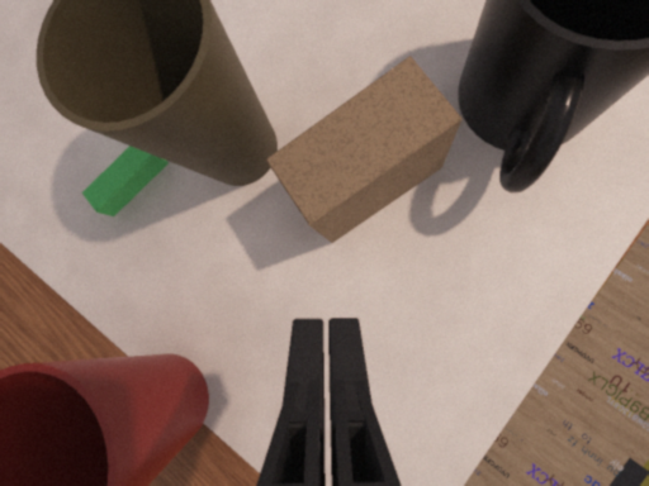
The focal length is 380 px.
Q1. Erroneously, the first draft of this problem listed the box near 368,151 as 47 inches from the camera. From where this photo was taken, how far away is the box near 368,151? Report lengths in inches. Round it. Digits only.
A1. 6

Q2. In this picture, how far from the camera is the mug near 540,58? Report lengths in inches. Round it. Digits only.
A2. 5

